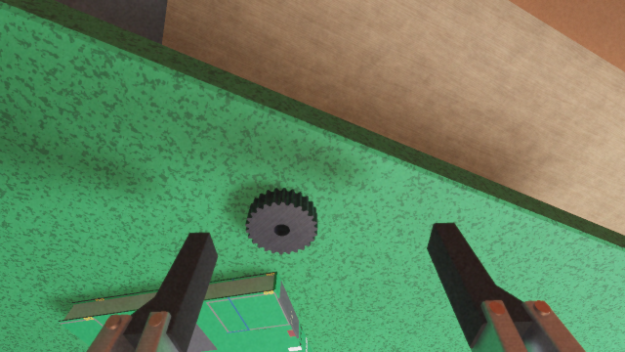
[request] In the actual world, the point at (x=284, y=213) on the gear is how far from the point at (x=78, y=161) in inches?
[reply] 4.5
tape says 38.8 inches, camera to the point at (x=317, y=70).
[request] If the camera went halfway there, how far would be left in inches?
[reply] 19.4
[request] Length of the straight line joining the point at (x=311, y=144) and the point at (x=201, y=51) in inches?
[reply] 37.8
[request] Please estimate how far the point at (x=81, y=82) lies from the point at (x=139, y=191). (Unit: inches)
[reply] 2.4
